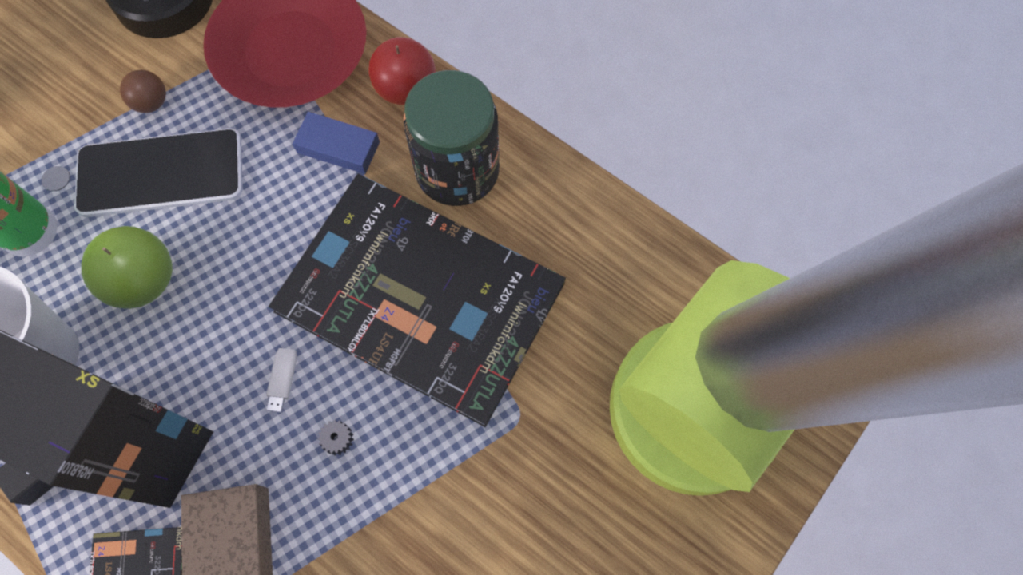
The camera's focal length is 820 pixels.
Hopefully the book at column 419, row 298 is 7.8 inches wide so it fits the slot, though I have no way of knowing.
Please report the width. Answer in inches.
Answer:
5.8 inches
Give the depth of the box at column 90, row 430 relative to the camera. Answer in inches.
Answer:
19.9 inches
